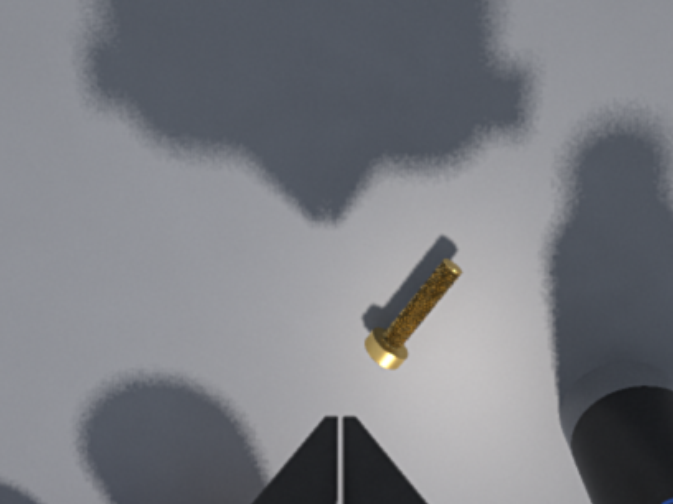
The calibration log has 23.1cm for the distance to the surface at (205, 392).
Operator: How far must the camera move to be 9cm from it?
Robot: 14.1cm.
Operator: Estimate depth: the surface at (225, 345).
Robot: About 22.2cm.
